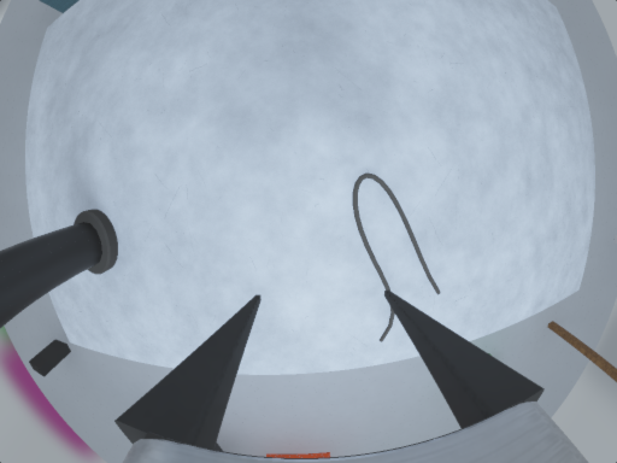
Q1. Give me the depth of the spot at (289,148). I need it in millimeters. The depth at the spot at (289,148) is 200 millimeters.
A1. 200 millimeters

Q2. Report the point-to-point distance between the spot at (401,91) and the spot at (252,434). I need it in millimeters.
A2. 1661 millimeters

